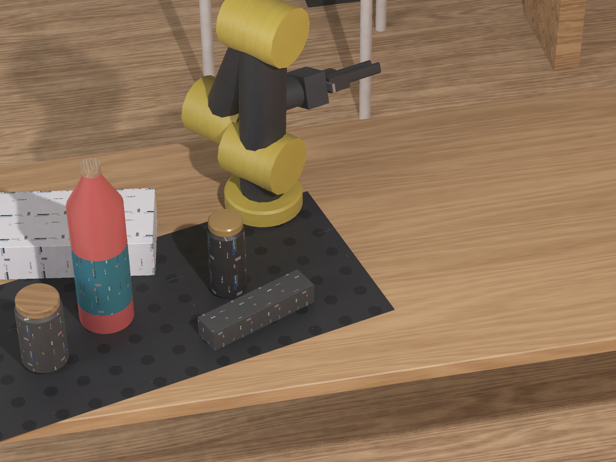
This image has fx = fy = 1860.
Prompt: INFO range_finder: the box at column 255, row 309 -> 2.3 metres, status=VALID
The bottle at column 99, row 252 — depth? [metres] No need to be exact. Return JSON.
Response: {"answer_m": 2.2}

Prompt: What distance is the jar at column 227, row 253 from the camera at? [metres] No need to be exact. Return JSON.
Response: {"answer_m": 2.3}

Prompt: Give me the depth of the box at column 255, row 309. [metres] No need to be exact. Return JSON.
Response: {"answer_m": 2.3}

